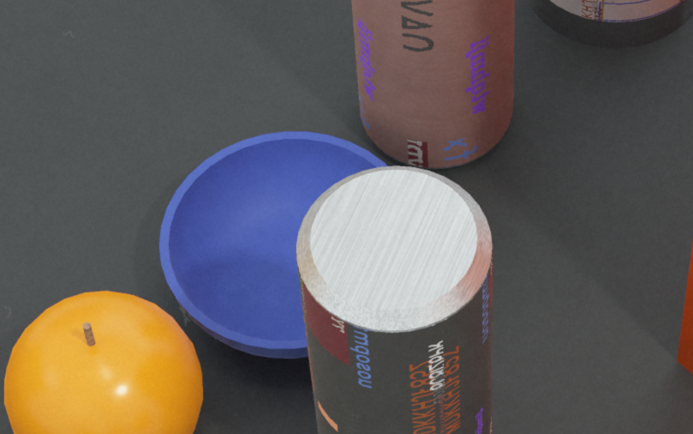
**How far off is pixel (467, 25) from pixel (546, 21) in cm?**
approx. 10.3cm

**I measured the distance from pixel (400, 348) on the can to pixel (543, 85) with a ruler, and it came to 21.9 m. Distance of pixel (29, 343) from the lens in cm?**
approx. 72.4cm

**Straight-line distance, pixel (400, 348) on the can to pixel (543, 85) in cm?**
About 21.9cm, going by the photo. Is 21.9 m a typo?

